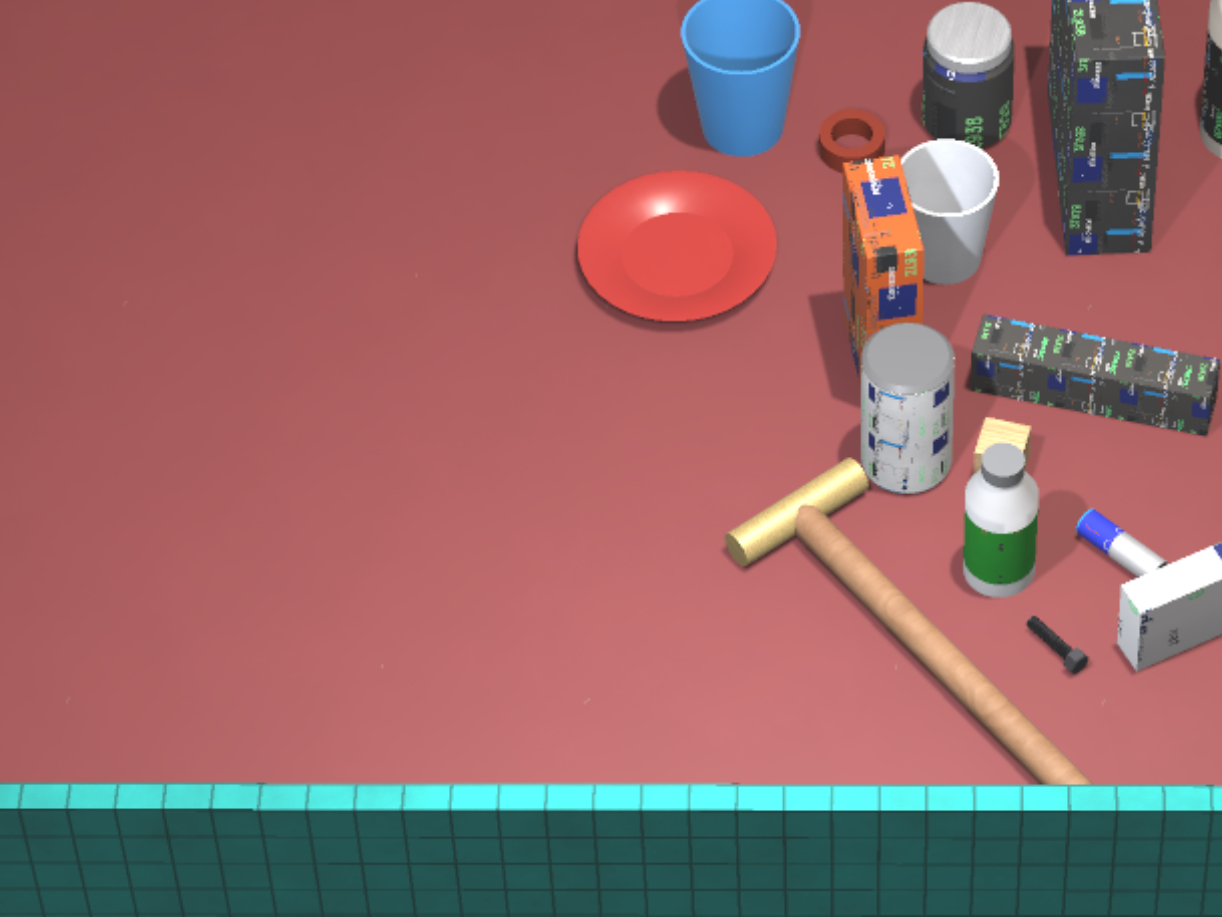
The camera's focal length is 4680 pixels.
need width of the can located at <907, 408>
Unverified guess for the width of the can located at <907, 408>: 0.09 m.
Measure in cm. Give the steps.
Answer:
Distance from the camera ≈ 332.1 cm
Opposite edges: (861, 408), (952, 408)
Apparent size = 952 − 861 = 91 px
True size = distance from the camera × apparent size ÷ focal length = 332.1 × 91 ÷ 4680 = 6.5 cm
